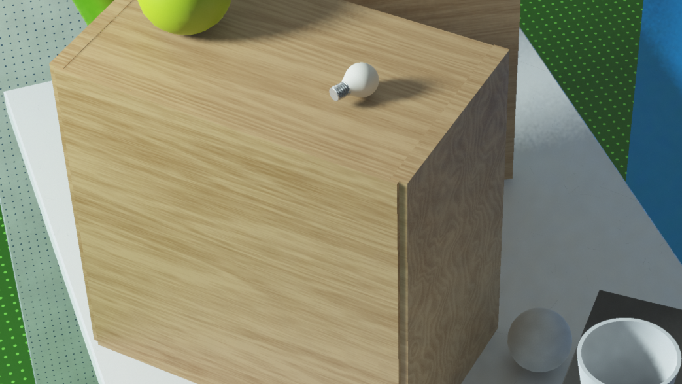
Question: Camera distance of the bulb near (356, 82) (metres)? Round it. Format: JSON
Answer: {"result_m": 1.5}

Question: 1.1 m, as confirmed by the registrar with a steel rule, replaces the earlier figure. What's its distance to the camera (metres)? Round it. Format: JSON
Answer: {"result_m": 1.1}

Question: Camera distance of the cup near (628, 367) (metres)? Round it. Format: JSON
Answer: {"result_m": 1.1}

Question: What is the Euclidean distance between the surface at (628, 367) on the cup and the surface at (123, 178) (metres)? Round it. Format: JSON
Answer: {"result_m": 0.3}

